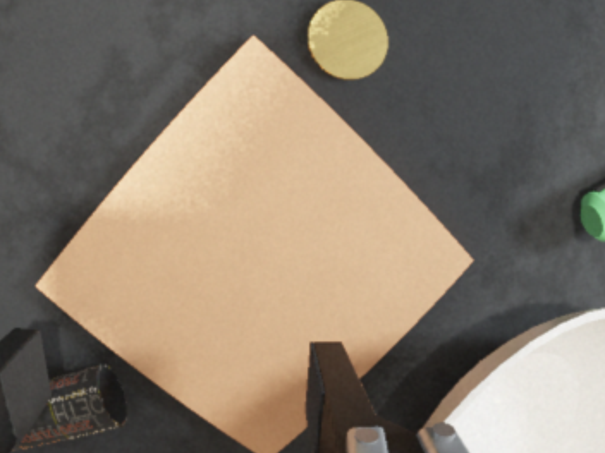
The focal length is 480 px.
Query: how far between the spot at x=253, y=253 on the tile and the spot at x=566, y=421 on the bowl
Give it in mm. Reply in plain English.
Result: It comes to 160 mm.
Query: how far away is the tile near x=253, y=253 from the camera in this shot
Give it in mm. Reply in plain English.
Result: Maybe 141 mm.
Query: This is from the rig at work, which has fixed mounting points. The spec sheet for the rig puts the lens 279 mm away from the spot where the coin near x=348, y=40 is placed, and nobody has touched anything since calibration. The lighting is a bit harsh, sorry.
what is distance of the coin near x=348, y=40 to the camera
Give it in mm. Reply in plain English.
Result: Based on your figure, 279 mm.
